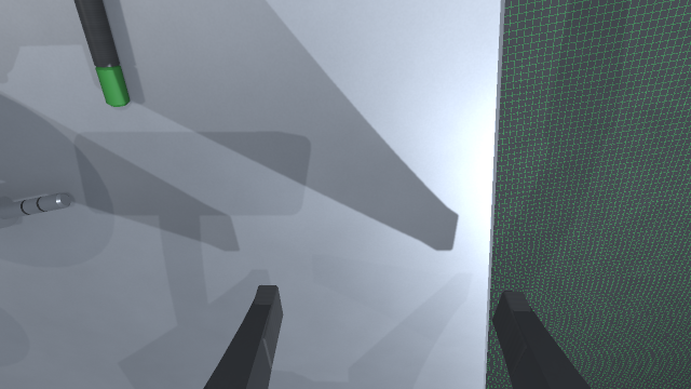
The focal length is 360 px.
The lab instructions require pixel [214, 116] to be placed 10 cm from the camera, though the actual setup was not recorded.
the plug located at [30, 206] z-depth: 14.3 cm
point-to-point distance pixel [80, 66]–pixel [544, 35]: 86.7 cm
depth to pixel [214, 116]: 12.9 cm
